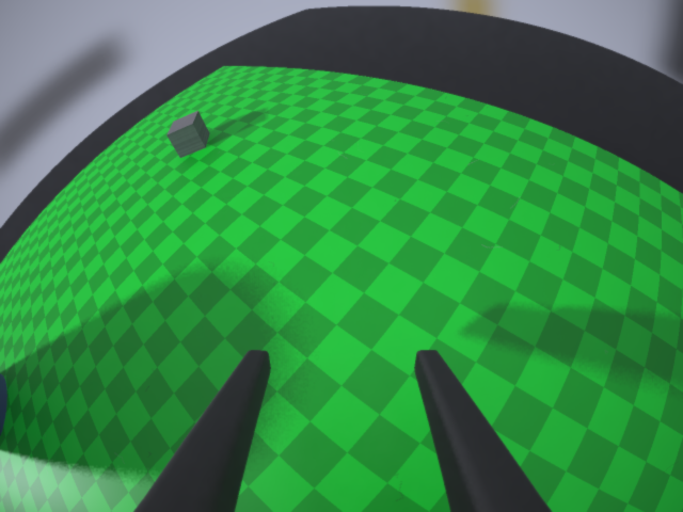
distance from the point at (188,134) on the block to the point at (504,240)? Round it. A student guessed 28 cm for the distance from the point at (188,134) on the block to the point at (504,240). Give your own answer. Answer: Roughly 23 cm
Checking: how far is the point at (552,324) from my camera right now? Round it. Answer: Roughly 10 cm
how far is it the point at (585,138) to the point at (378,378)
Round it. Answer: Roughly 184 cm
